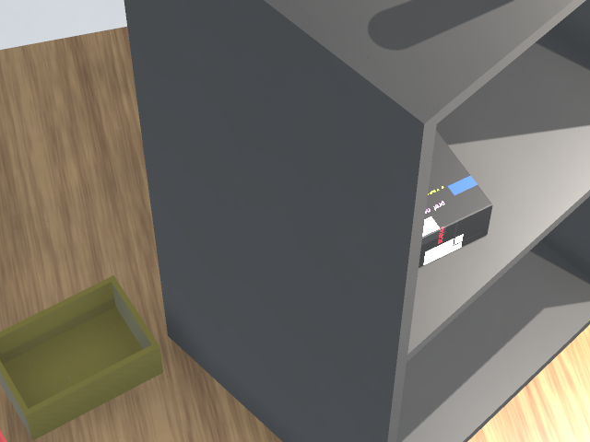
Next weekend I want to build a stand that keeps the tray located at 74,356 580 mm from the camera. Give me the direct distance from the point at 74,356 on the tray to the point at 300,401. approx. 223 mm
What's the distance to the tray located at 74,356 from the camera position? approx. 1286 mm
